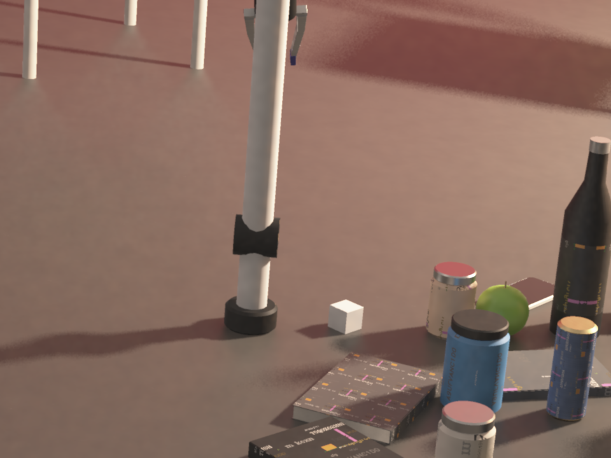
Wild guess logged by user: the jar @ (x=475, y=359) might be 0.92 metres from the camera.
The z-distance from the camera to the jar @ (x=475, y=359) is 2.43 metres.
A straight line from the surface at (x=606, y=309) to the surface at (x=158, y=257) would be 0.71 metres long.
